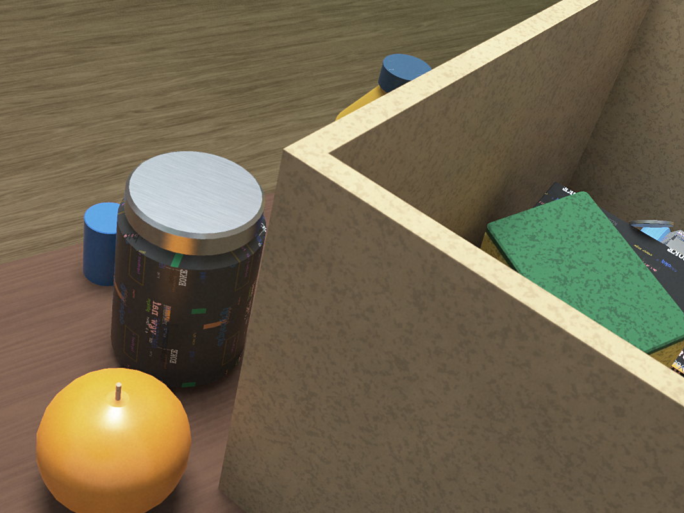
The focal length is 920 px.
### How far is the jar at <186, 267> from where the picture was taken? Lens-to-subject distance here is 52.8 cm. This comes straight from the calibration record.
52.8 cm.

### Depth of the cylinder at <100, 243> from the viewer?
Approximately 63.3 cm.

